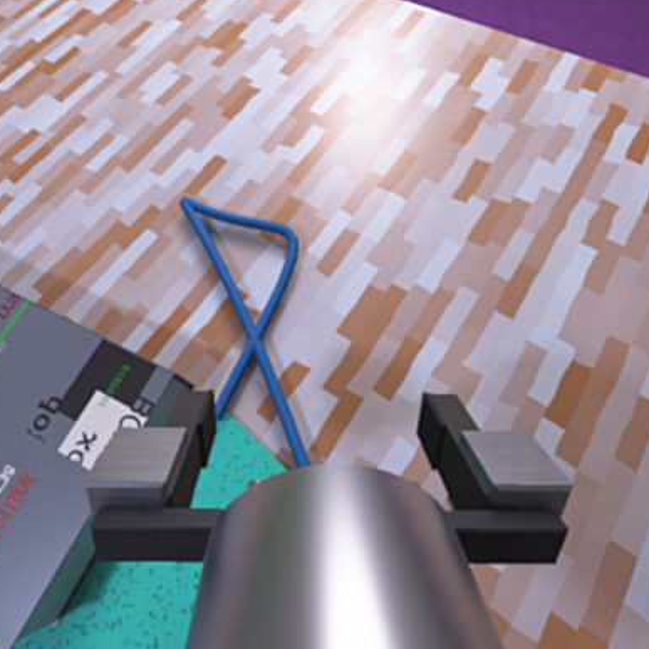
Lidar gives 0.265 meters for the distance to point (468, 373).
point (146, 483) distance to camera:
0.114 meters
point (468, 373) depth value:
0.265 meters
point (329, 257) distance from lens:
0.297 meters
